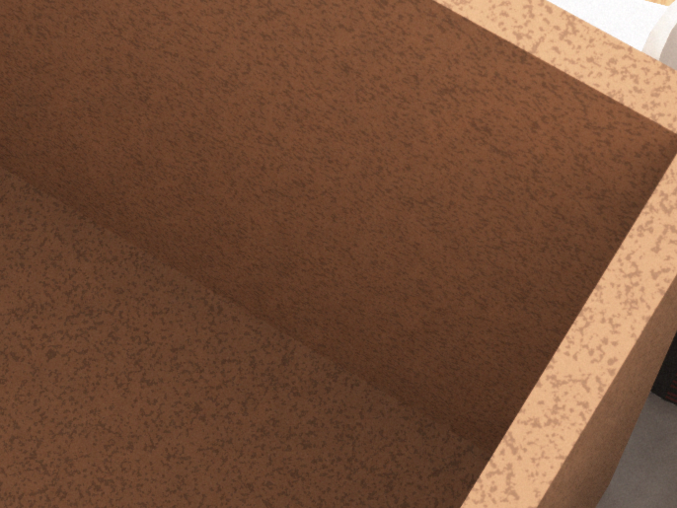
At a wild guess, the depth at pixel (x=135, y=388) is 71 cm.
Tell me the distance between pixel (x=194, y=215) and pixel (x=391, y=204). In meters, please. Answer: 0.089 m
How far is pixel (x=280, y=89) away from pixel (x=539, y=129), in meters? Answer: 0.068 m
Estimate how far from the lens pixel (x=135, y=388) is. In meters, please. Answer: 0.602 m
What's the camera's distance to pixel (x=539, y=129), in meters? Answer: 0.419 m
